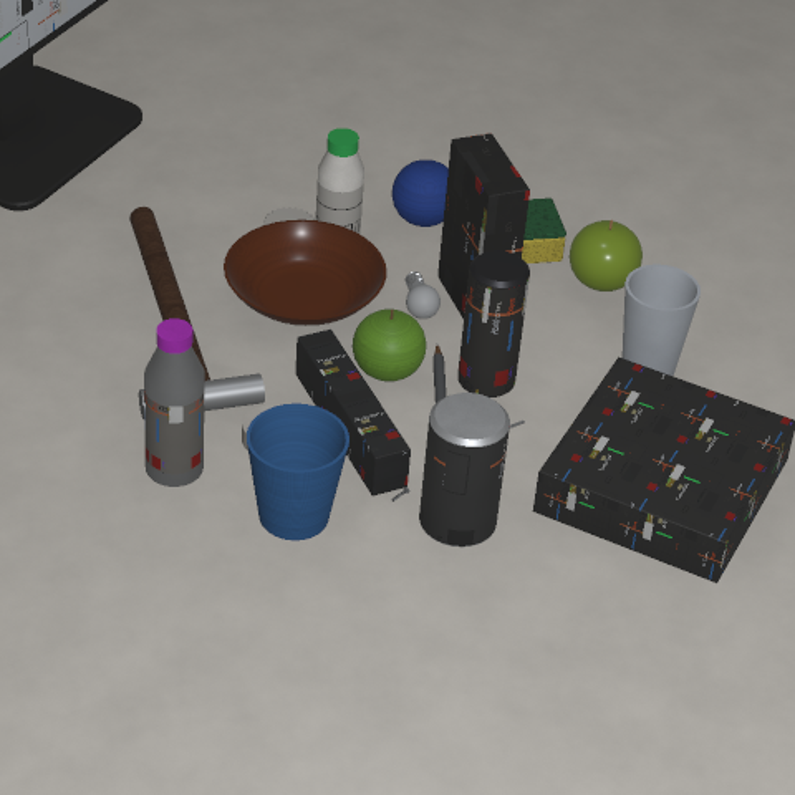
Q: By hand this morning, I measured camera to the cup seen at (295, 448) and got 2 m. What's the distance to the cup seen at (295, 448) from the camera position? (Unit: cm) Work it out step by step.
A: Distance from the camera = 200.0 cm, as given
So the depth is 200.0 cm.
